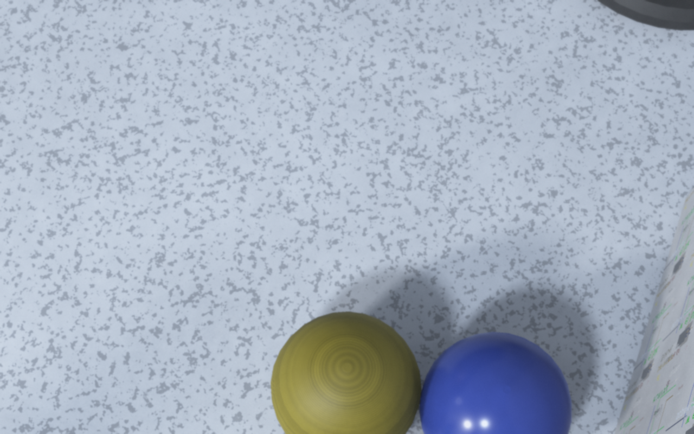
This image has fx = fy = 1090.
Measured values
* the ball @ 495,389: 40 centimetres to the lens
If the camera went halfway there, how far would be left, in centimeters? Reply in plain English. It works out to 20 centimetres.
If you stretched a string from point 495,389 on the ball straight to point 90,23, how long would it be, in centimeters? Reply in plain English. The straight-line distance between point 495,389 on the ball and point 90,23 is 26.8 centimetres.
